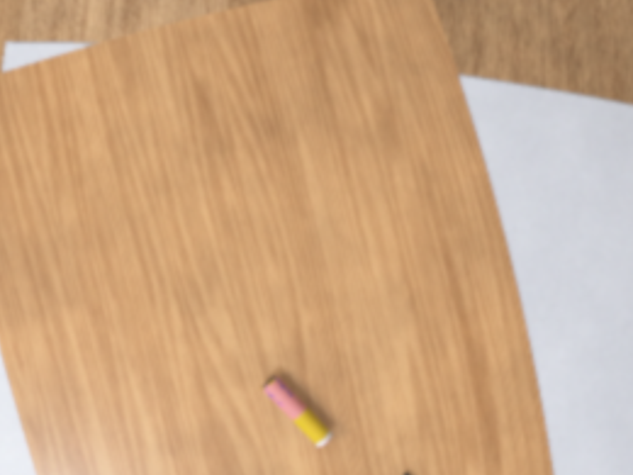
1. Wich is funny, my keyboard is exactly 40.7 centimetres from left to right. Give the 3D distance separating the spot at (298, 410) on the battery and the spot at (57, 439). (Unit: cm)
About 12.9 centimetres apart.
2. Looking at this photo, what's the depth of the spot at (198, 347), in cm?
Somewhere near 35.5 centimetres.
